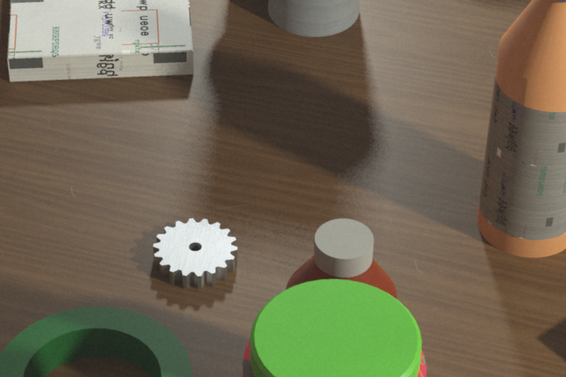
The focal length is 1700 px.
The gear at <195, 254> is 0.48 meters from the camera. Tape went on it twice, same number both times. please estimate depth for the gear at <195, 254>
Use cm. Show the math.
Distance from the camera ≈ 48.0 cm (your figure)
There's nothing to calculate: the depth is 48.0 cm.
